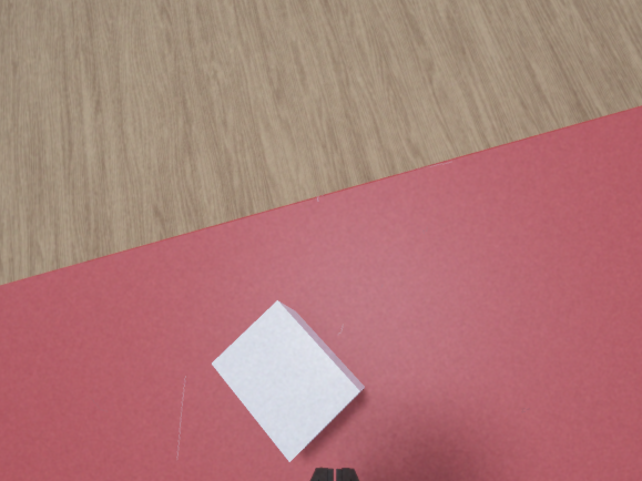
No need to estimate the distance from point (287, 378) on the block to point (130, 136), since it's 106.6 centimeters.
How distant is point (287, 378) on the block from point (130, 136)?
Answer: 106.6 centimeters
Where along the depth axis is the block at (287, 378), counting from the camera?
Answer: 21.5 centimeters
